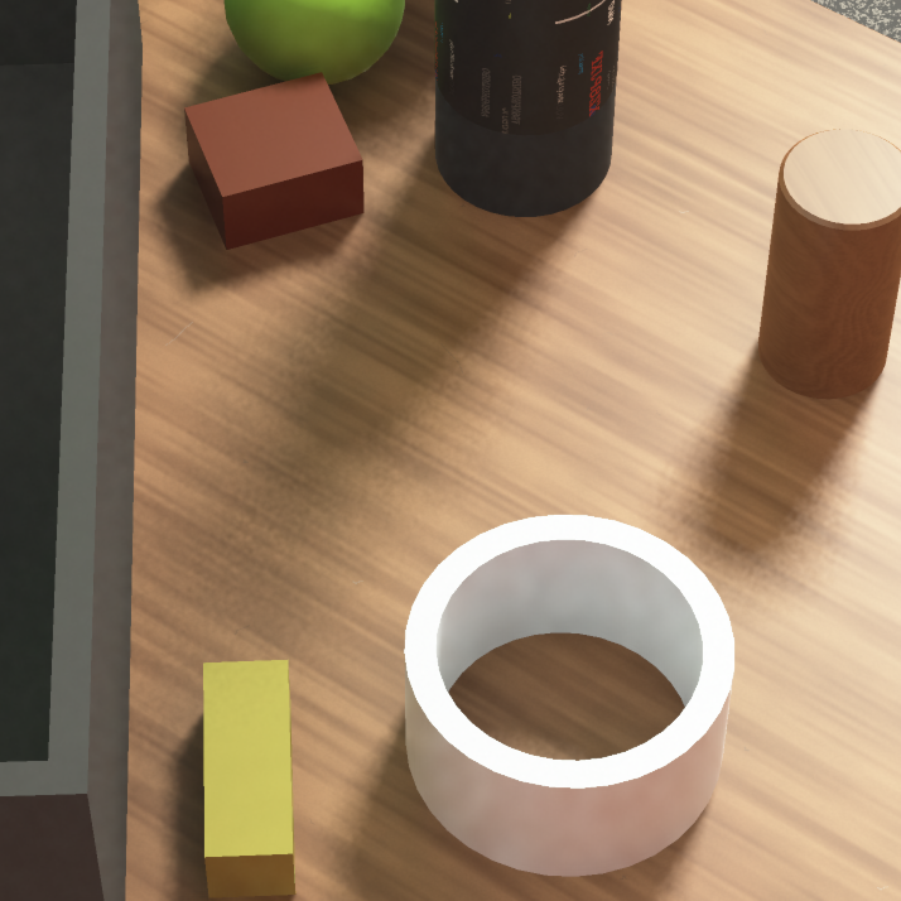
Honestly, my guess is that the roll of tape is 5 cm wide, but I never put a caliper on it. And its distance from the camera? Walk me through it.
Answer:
Real span ~ 9.1 cm
Edge pixels: (405, 695), (730, 695)
Span in pixels = 730 - 405 = 325 px
Focal length ~ 3300 px
Distance from the camera = focal length * real span / span in pixels = 3300 * 9.1 / 325 = 92.4 cm
